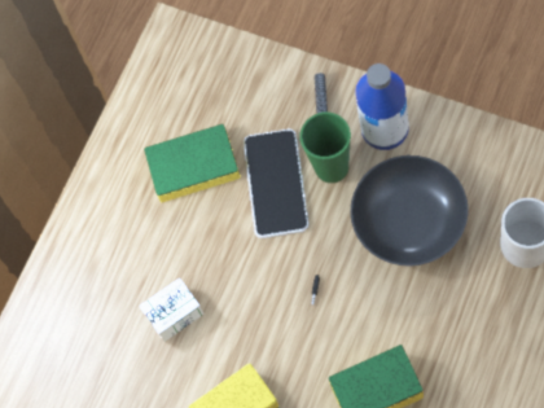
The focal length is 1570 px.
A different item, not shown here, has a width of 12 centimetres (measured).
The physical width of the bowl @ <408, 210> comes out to 15 centimetres.
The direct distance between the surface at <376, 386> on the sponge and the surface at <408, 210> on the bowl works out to 25 centimetres.
